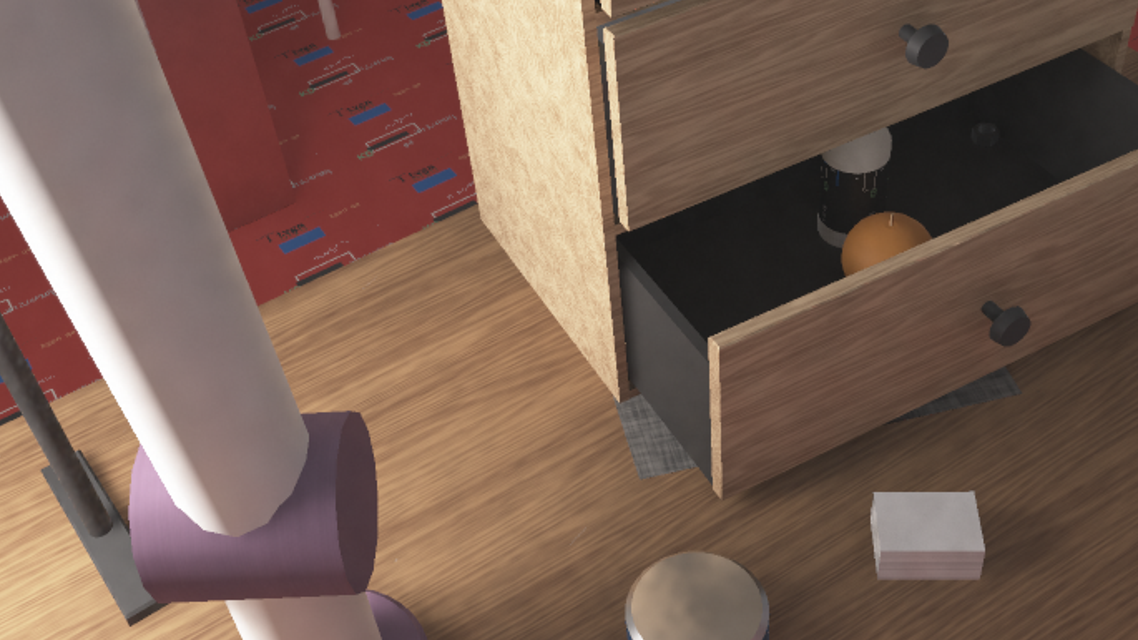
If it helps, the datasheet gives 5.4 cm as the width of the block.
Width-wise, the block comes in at 5.4 cm.
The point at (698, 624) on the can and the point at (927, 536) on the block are 13 cm apart.
